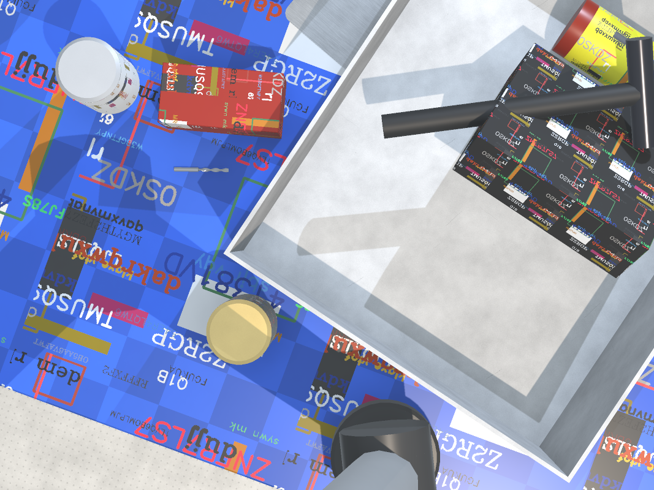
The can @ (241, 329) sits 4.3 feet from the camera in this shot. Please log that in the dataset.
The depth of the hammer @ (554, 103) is 4.3 feet.
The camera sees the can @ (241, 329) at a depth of 4.3 feet.
